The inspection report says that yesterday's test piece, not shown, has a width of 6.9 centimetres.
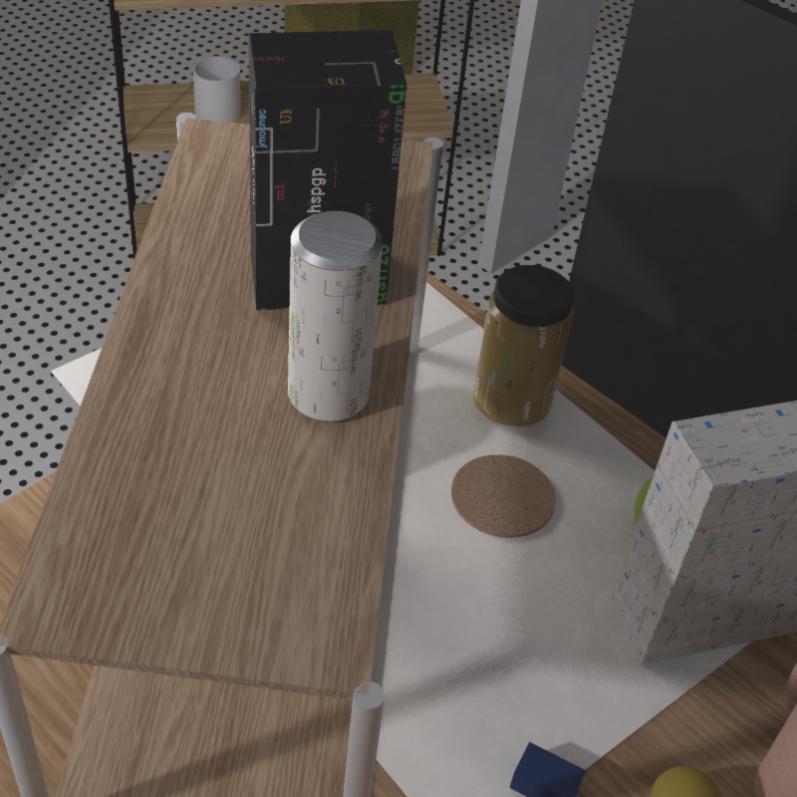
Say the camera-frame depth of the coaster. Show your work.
Actual size ≈ 8.9 cm
Opposite edges: (451, 496), (555, 496)
Size in the image = 555 − 451 = 104 px
Focal length ≈ 1240 px
Depth = focal length × actual size ÷ size in the image = 1240 × 8.9 ÷ 104 = 106.1 cm
